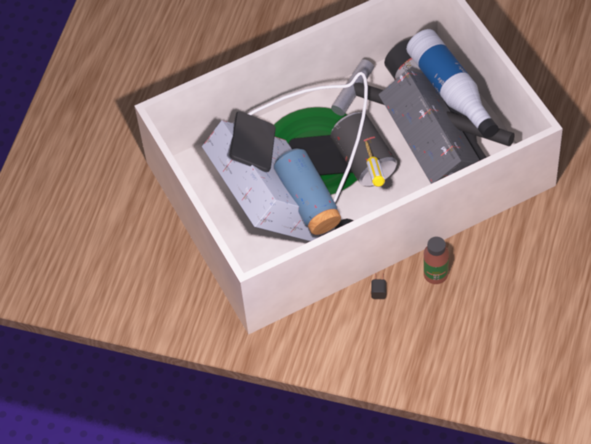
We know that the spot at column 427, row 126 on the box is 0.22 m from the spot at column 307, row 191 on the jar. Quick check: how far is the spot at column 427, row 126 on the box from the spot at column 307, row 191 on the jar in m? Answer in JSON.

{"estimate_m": 0.22}

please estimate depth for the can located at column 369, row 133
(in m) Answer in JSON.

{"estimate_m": 2.55}

